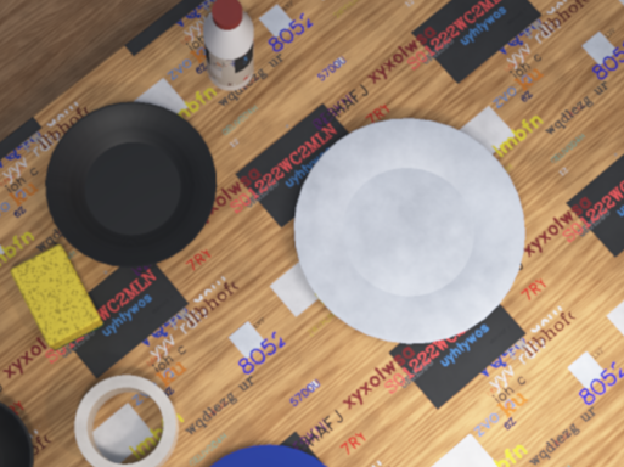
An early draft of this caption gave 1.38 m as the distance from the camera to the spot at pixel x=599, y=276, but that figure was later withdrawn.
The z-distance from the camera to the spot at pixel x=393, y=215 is 1.37 m.
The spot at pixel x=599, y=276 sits 1.37 m from the camera.
